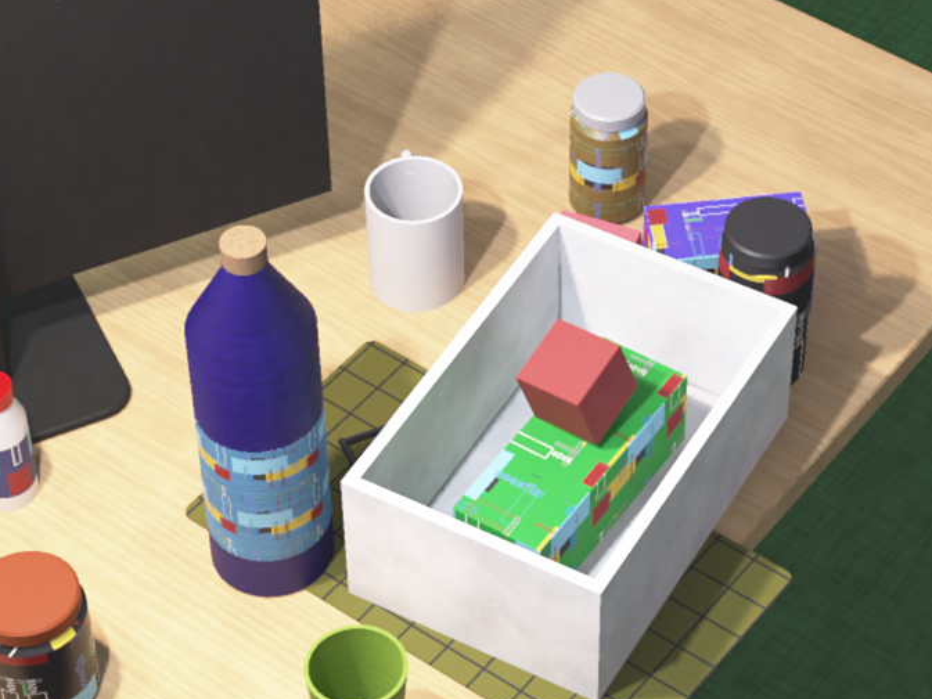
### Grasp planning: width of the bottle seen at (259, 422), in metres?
0.09 meters.

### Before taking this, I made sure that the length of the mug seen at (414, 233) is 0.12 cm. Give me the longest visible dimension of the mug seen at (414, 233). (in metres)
I think there's been a mix-up: it looks like 0.12 meters, not 0.12 cm.

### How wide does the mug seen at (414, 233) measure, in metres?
0.07 meters.

